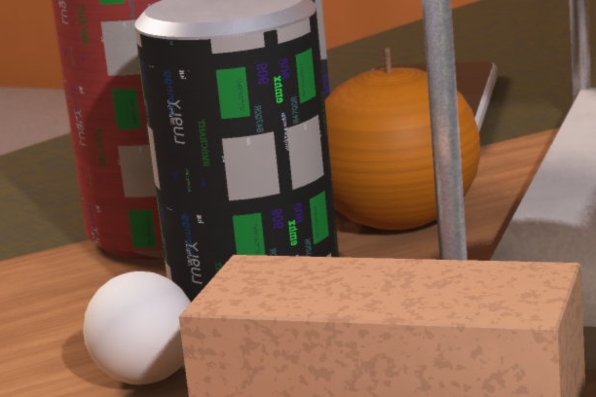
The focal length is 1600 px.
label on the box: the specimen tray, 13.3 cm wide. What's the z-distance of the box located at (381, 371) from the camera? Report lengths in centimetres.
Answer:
45.6
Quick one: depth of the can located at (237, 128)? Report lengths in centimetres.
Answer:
56
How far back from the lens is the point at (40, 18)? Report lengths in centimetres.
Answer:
415.4
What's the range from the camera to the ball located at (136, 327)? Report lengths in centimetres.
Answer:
54.5
